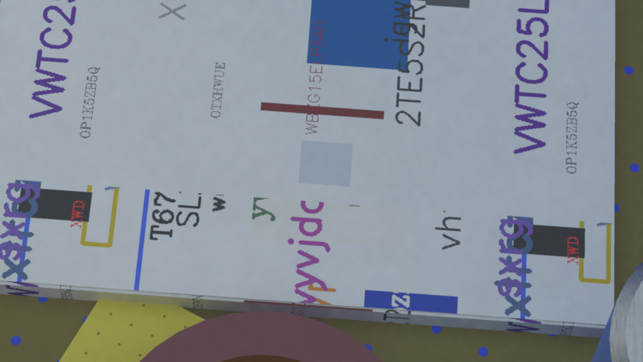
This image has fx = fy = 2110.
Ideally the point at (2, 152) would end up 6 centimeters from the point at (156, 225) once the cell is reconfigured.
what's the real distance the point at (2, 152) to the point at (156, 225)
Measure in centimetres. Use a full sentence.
The segment joining the point at (2, 152) and the point at (156, 225) has a length of 6.1 centimeters.
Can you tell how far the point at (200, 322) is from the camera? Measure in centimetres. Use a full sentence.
Measured from the camera, the point at (200, 322) is 71.9 centimeters away.
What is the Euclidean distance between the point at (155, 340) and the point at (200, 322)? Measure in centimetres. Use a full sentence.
The straight-line distance between the point at (155, 340) and the point at (200, 322) is 1.7 centimeters.
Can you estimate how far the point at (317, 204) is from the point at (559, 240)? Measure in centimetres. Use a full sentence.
Measured point to point, the point at (559, 240) and the point at (317, 204) are 8.5 centimeters apart.
